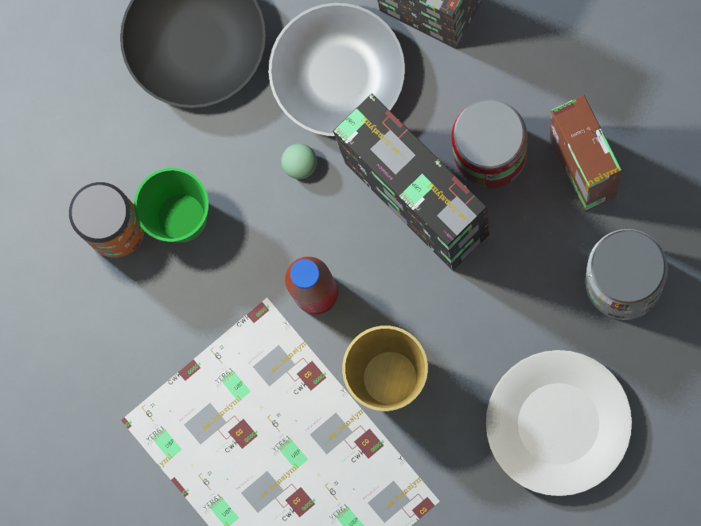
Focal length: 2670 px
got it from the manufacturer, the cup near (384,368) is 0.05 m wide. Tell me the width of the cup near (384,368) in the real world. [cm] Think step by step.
Actual span: about 5.0 cm (from the question)
There's nothing to calculate: the width is 5.0 cm.
